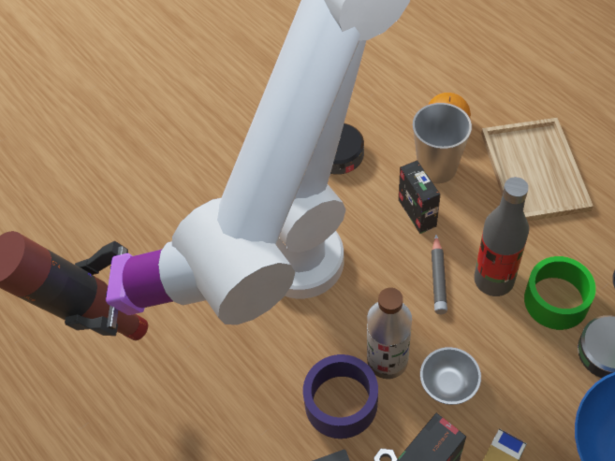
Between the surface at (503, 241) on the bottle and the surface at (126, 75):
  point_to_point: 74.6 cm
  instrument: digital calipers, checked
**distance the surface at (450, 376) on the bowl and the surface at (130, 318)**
Approximately 43 cm

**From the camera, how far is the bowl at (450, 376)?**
Approximately 118.7 cm

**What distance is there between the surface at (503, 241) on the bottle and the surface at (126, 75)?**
74.6 cm

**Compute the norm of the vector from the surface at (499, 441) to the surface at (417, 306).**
Approximately 23.4 cm

